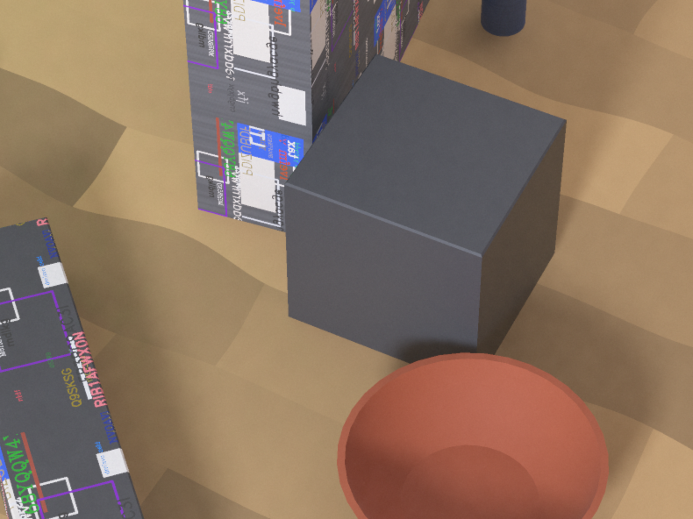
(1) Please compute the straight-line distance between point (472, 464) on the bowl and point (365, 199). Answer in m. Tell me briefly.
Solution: About 0.112 metres apart.
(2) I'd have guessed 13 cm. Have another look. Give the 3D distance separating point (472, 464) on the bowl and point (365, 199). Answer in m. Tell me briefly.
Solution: 0.112 metres
